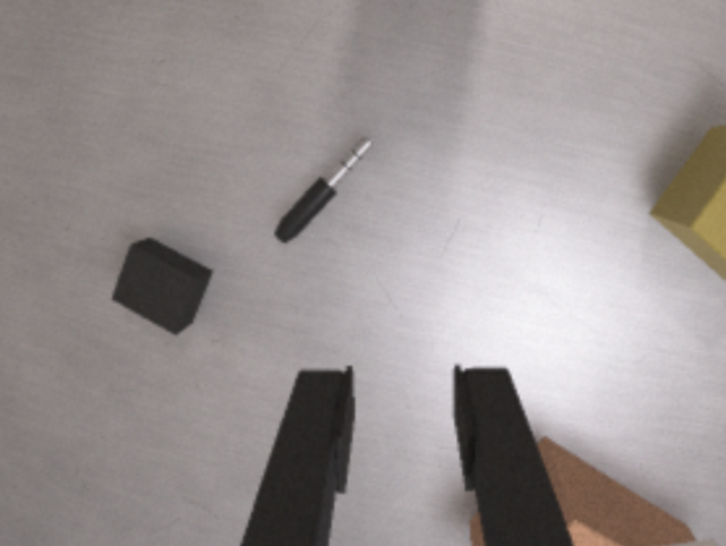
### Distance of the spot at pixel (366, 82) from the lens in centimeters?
29.8 centimeters

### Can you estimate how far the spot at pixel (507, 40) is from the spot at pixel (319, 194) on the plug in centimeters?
11.8 centimeters

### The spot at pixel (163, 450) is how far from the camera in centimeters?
35.2 centimeters

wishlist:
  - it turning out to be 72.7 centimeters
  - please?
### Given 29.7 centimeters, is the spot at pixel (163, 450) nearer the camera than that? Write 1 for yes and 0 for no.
0

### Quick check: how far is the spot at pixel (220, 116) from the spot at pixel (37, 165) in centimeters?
11.7 centimeters

